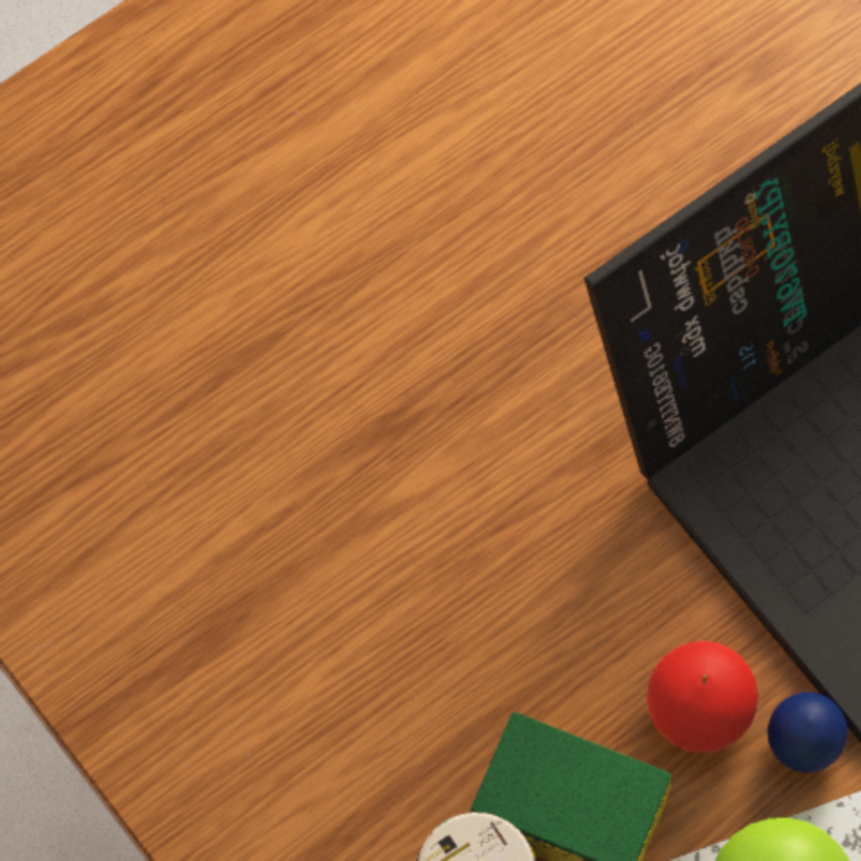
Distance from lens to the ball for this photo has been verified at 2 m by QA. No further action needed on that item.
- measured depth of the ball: 2 m
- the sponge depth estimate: 2 m
